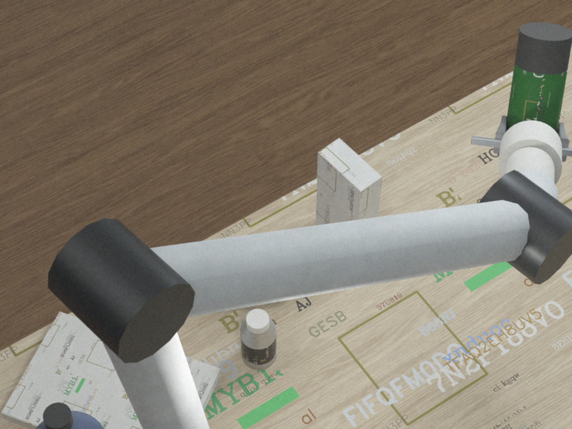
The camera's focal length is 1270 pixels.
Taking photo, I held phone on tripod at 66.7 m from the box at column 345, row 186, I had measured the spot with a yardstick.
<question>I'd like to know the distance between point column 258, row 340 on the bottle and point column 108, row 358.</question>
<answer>8.3 inches</answer>
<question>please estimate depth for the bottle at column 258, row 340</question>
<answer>65.4 inches</answer>
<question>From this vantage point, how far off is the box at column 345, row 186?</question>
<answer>About 66.7 inches, going by the photo. Is 66.7 m a typo?</answer>
